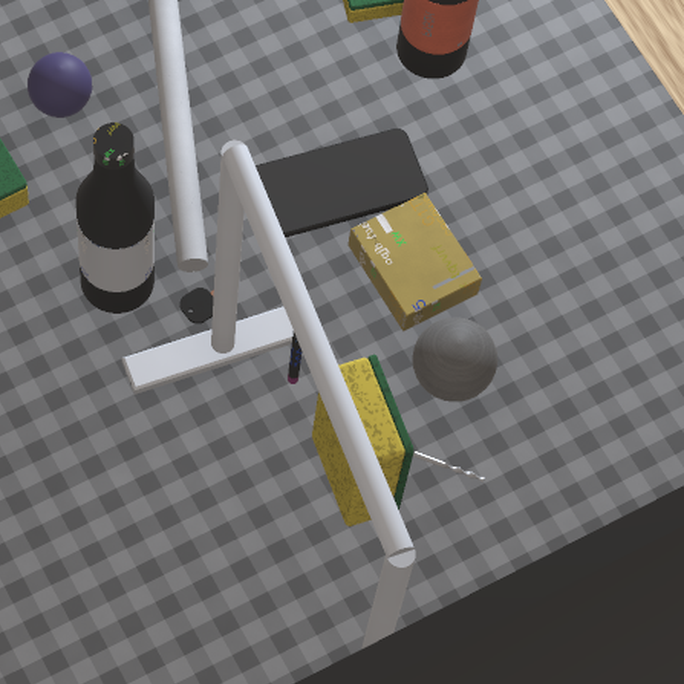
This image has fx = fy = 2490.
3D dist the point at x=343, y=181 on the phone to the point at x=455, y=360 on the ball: 0.7 feet
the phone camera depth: 6.7 feet
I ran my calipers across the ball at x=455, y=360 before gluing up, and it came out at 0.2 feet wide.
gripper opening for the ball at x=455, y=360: 0.2 feet
